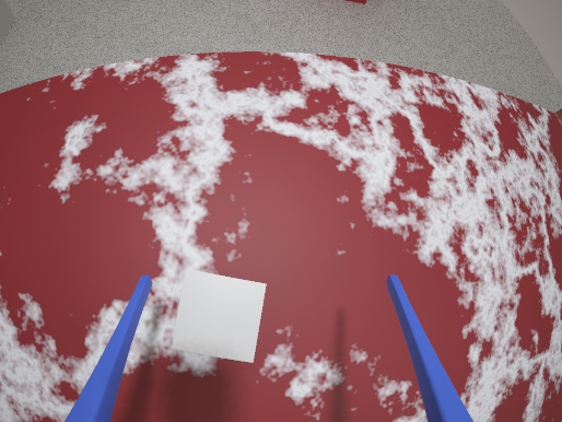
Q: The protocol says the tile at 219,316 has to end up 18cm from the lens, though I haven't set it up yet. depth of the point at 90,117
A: I'd say 18cm.
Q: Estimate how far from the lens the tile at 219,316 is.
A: It's roughly 15.6cm from the lens.
